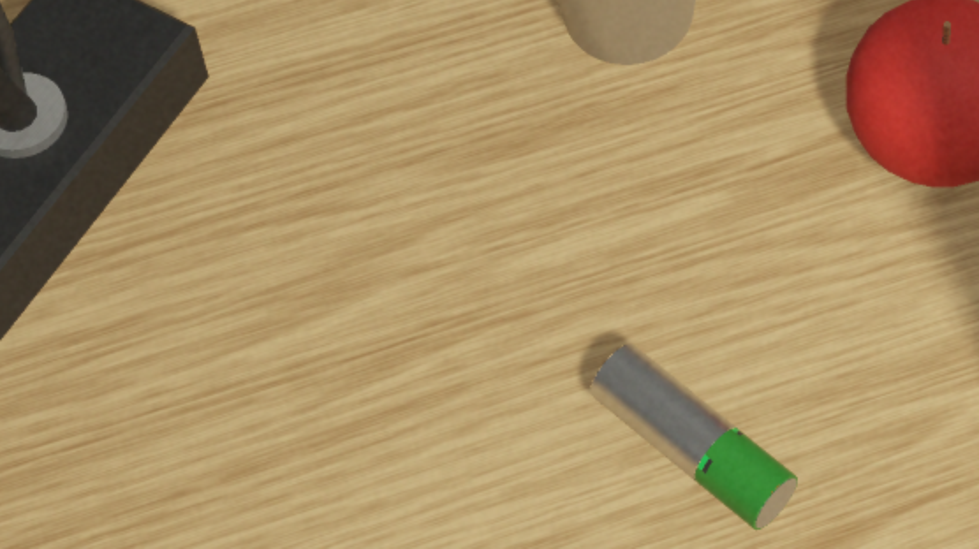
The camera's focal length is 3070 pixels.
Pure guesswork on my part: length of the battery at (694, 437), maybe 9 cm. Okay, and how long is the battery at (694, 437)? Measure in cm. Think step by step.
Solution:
Distance ~ 95.8 cm
Opposite edges: (604, 363), (783, 508)
Apparent span = sqrt((783 - 604)**2 + (508 - 363)**2) = 230 px
Actual span = distance * apparent span / focal length = 95.8 * 230 / 3070 = 7.2 cm
